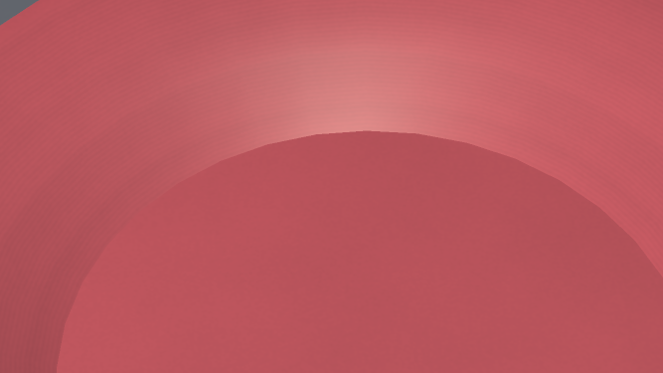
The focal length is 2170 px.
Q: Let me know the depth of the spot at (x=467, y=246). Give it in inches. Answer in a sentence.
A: The z-distance from the camera to the spot at (x=467, y=246) is 14.4 in.
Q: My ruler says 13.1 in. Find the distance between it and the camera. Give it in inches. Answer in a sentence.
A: The spot at (x=467, y=246) has a depth from the camera of 13.1 in.
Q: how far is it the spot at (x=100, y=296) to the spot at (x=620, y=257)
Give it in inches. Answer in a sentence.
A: The distance from the spot at (x=100, y=296) to the spot at (x=620, y=257) is 3.1 in.
